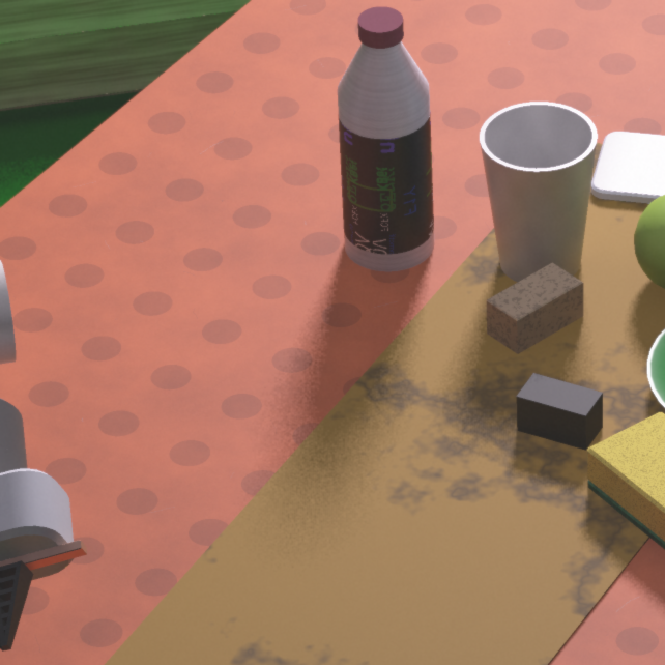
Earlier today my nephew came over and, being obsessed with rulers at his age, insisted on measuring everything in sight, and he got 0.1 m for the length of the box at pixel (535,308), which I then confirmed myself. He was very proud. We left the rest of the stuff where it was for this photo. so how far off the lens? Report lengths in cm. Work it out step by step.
Actual size = 10.0 cm (from the question)
Opposite edges: (489, 334), (580, 282)
Size in the image = sqrt((580 - 489)^2 + (334 - 282)^2) = 105 px
Focal length ≈ 5270 px
Depth = focal length * actual size / size in the image = 5270 * 10.0 / 105 = 501.9 cm
